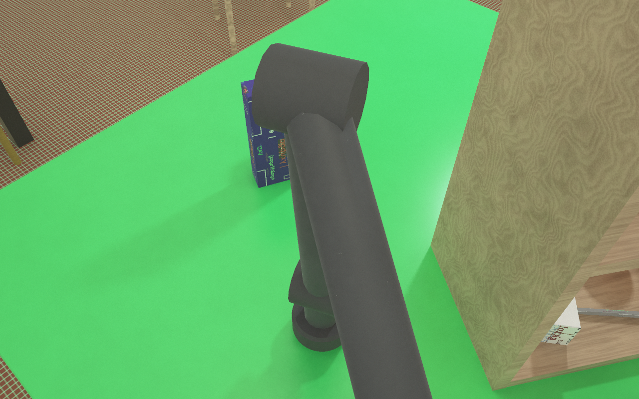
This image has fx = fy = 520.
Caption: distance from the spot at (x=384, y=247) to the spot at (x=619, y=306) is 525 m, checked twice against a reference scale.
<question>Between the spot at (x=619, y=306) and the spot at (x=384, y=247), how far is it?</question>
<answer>That 525 m doesn't fit this picture. I'd estimate 525 millimeters.</answer>
